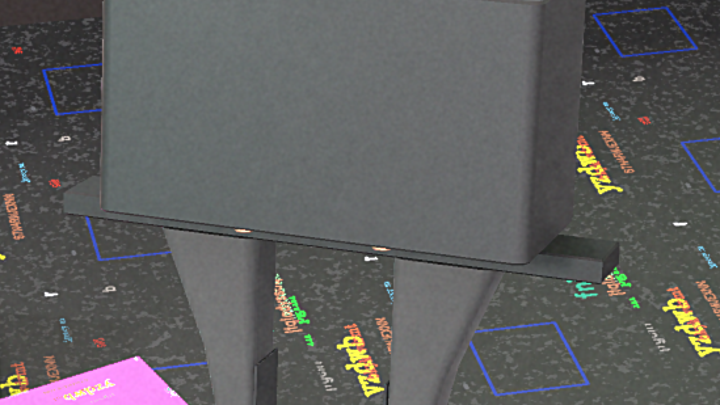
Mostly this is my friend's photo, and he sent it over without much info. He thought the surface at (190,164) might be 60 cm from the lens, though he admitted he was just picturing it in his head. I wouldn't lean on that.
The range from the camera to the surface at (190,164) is 68.1 cm.
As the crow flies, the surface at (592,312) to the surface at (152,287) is 20.2 cm.
